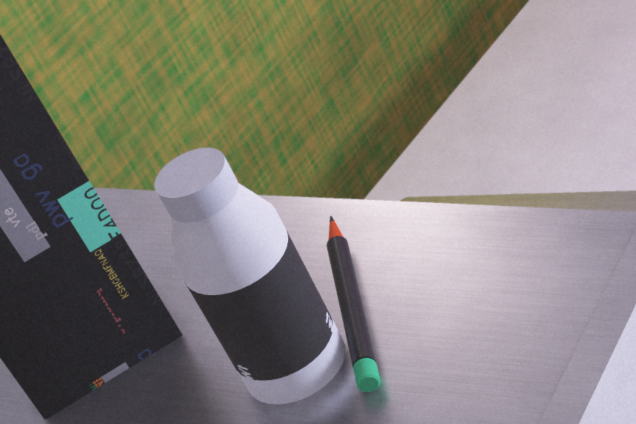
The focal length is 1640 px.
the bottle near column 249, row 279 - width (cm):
4.5
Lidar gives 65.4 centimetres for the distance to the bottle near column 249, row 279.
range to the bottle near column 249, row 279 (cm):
65.4
